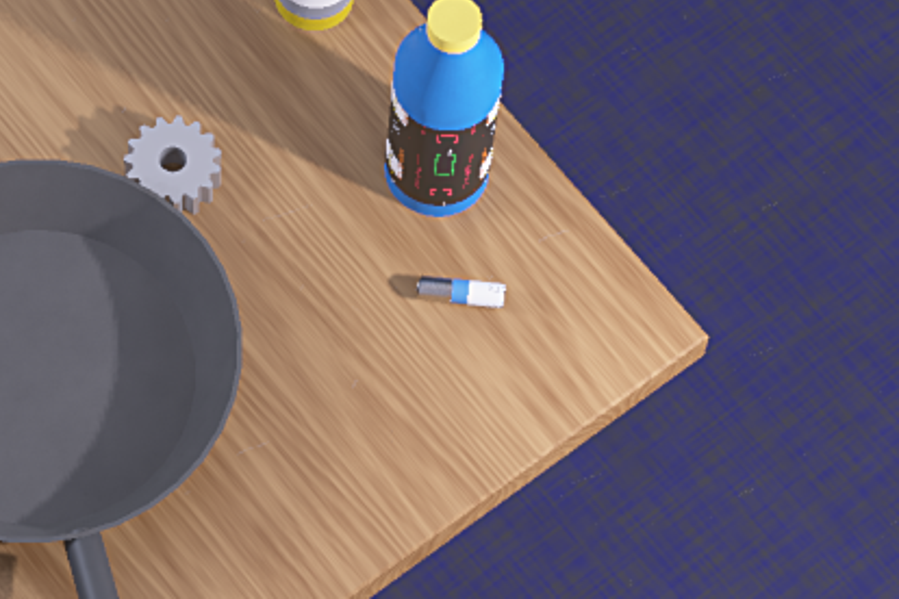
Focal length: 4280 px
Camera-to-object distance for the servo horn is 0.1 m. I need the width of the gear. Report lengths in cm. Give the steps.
Depth ≈ 253.4 cm
Endpoints: (140, 136), (217, 185)
Apparent size = √((217 − 140)² + (185 − 136)²) = 91 px
Physical size = depth × apparent size ÷ focal length = 253.4 × 91 ÷ 4280 = 5.4 cm
